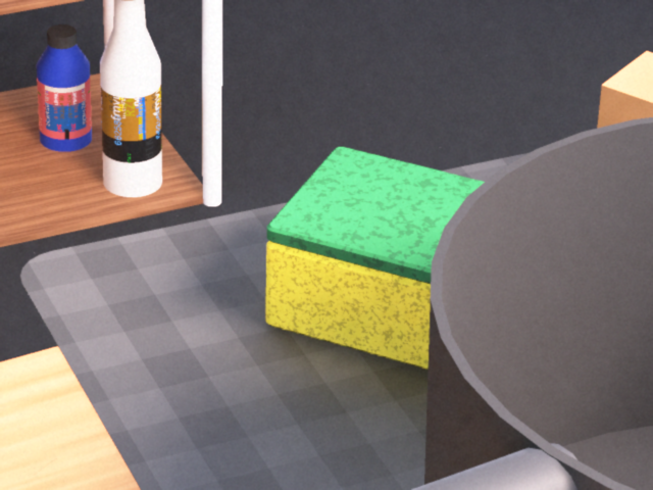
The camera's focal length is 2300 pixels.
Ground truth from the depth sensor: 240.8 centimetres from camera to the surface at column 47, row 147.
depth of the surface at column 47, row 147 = 240.8 centimetres
